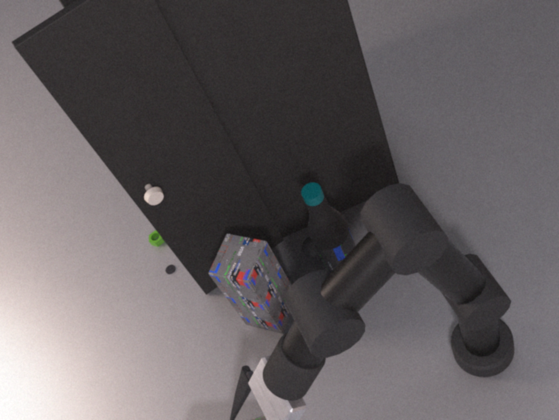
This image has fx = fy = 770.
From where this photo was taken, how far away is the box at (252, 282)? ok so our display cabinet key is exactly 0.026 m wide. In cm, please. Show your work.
Real span ≈ 9.9 cm
Endpoints: (229, 302), (279, 265)
Span in the image = √((279 - 229)² + (302 - 265)²) = 62 px
Distance from the camera = focal length × real span / span in the image = 770 × 9.9 / 62 = 123.0 cm
